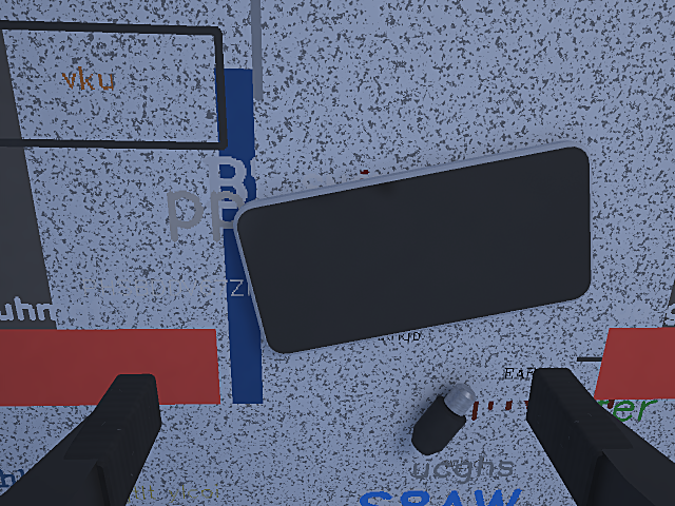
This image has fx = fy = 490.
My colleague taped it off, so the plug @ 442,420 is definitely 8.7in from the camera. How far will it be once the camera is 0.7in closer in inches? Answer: 8in
